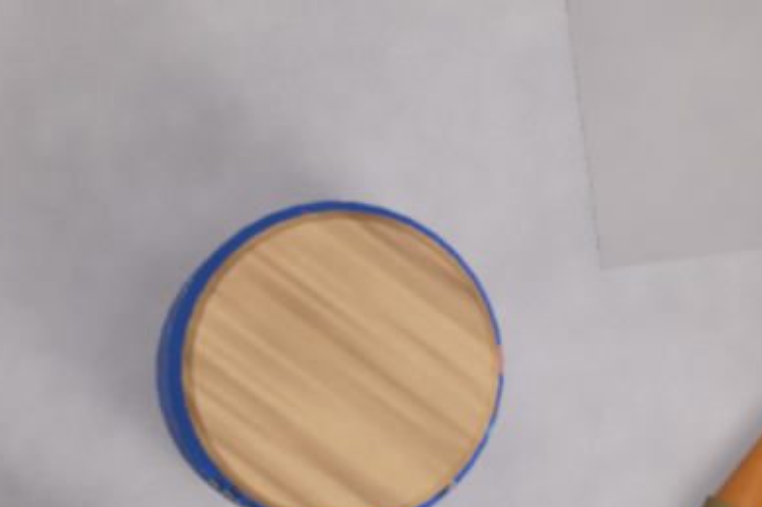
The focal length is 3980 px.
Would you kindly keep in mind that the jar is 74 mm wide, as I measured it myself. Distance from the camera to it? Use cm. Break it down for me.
True span ≈ 7.4 cm (given)
Endpoints: (214, 251), (453, 489)
Apparent span = √((453 − 214)² + (489 − 251)²) = 337 px
Distance = focal length × true span / apparent span = 3980 × 7.4 / 337 = 87.4 cm
